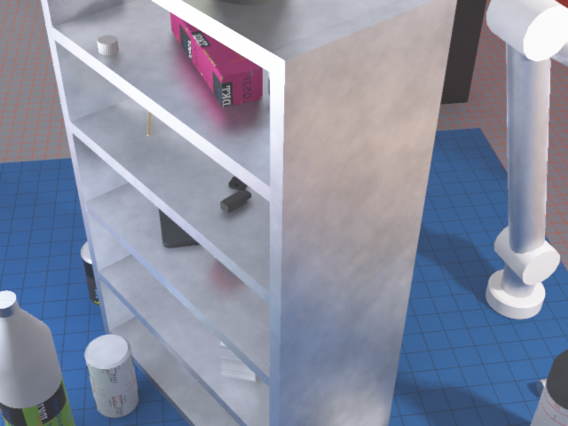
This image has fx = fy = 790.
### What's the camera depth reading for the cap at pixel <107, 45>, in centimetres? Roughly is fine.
Roughly 91 centimetres from the viewpoint.

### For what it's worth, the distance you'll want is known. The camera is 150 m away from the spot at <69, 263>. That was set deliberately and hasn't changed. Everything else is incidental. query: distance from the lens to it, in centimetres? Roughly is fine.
It looks closer to 146 centimetres, so I'd double-check that 150 m.

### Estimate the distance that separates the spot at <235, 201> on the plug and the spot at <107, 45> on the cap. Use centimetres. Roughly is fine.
About 23 centimetres, straight-line.

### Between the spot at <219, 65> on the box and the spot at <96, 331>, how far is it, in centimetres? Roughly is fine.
That's roughly 67 centimetres.

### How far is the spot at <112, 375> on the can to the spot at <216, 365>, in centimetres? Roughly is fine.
It's about 16 centimetres.

